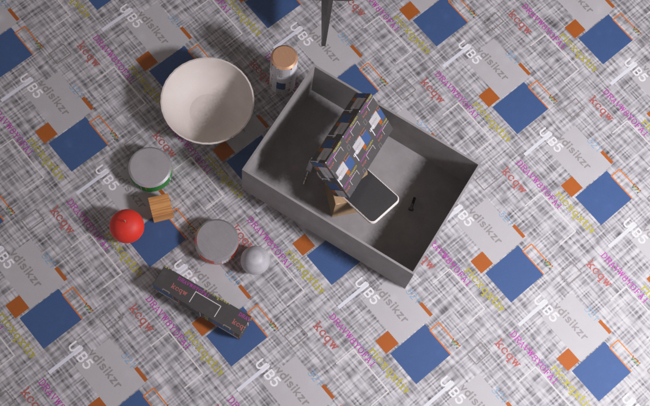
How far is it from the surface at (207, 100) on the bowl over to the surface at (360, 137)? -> About 0.36 m, straight-line.
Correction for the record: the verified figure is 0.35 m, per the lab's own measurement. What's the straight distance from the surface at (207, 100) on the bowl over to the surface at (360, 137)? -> 0.35 m
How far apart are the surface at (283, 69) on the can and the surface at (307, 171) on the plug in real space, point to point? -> I get 0.21 m.
